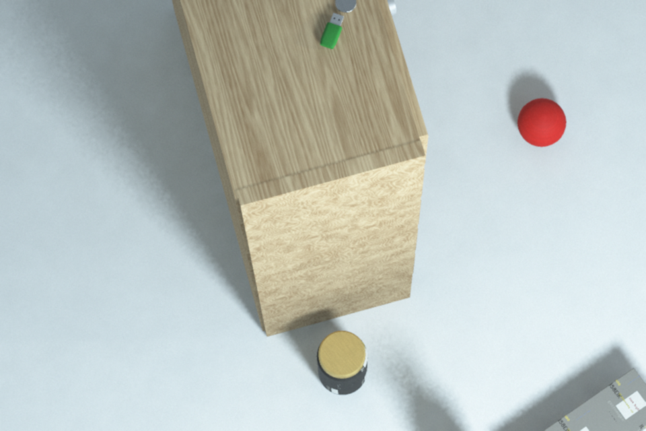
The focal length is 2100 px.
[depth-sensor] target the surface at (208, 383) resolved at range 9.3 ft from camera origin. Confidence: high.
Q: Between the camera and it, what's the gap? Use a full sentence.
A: Along the camera's viewing axis, the surface at (208, 383) is 9.3 ft out.
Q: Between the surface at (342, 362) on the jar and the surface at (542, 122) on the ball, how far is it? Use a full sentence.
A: Taking depth into account, the surface at (542, 122) on the ball and the surface at (342, 362) on the jar are 1.4 ft apart.
